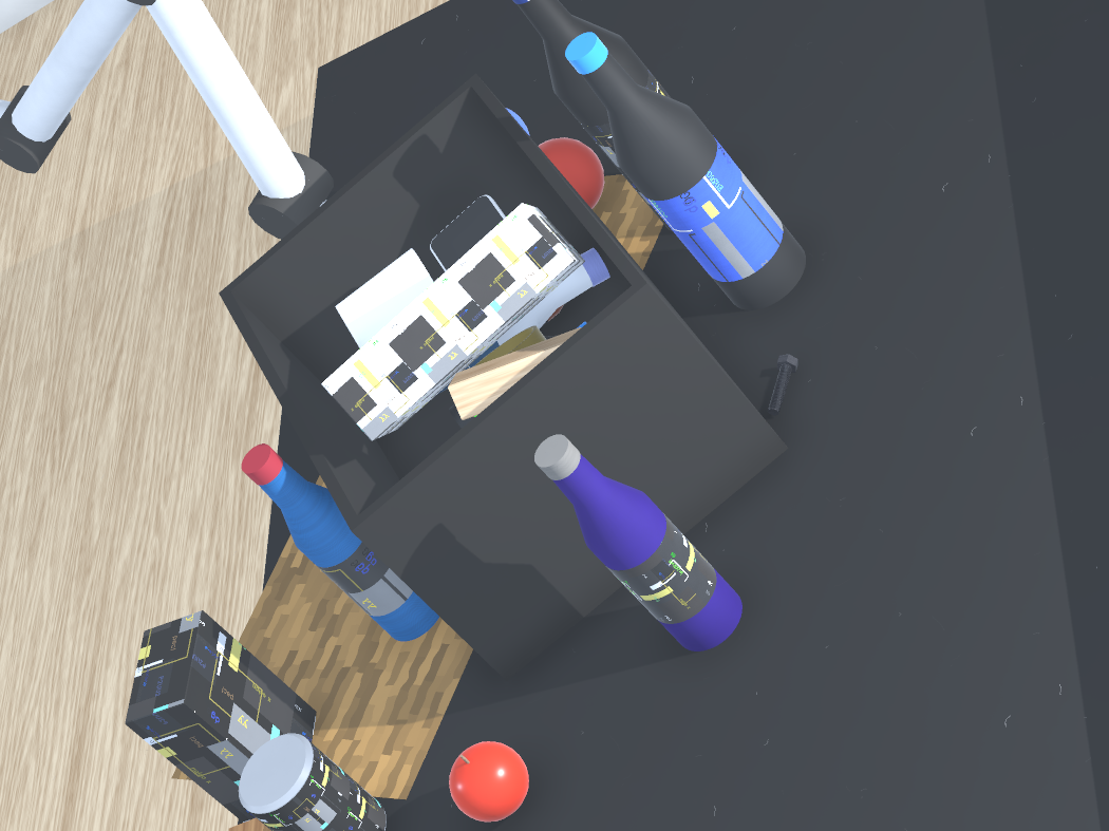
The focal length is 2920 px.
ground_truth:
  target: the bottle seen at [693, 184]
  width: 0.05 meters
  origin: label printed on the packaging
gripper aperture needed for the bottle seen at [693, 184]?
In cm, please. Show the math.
True size = 5.0 cm, as given
So the width is 5.0 cm.
